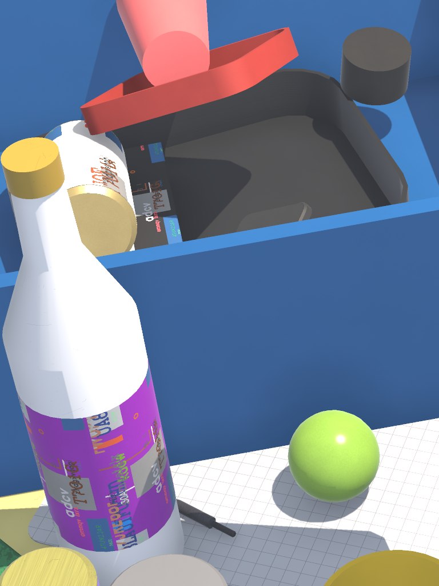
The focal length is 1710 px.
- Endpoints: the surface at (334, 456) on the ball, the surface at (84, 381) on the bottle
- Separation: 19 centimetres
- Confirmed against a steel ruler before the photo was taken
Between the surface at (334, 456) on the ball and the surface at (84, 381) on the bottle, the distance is 19 centimetres.
